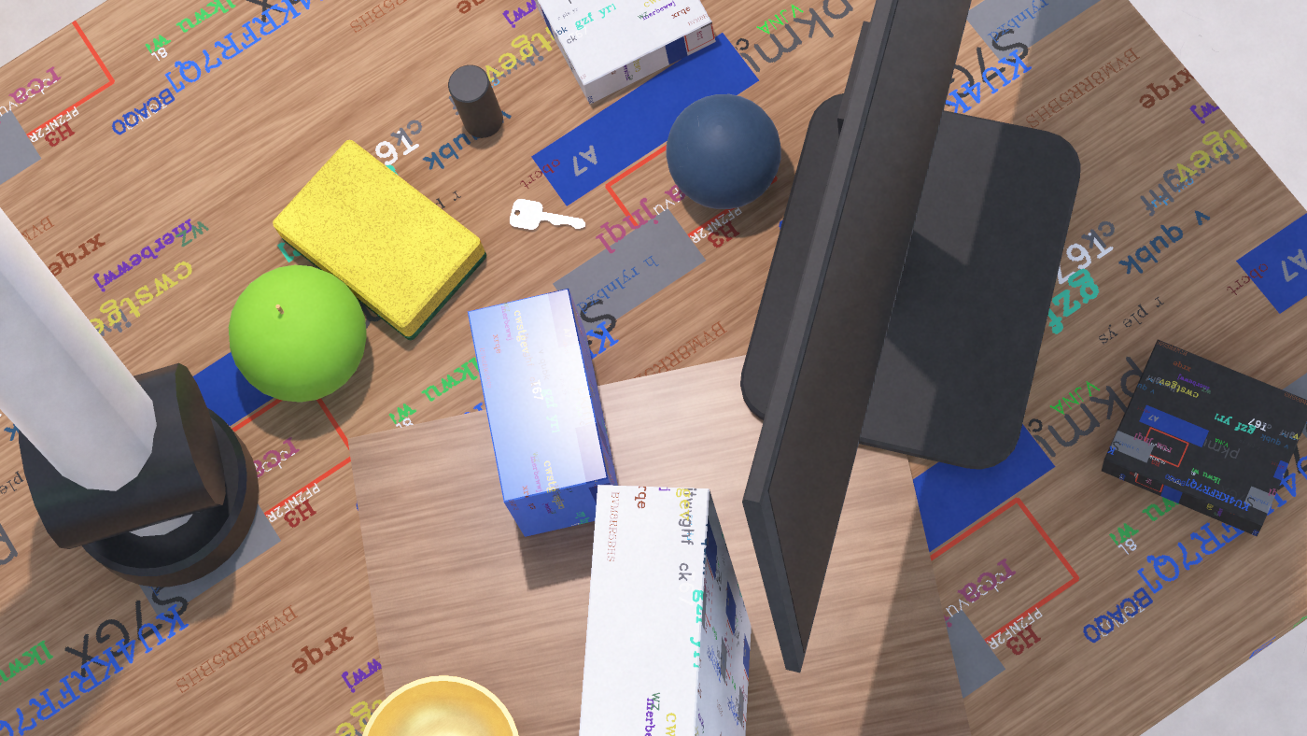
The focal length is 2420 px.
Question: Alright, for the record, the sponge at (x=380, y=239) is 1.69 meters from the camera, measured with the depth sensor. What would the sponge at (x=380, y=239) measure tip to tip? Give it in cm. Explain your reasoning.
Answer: Distance = 169.0 cm (as stated)
Edge pixels: (309, 182), (452, 295)
Apparent span = sqrt((452 - 309)^2 + (295 - 182)^2) = 182 px
Physical span = distance * apparent span / focal length = 169.0 * 182 / 2420 = 12.7 cm
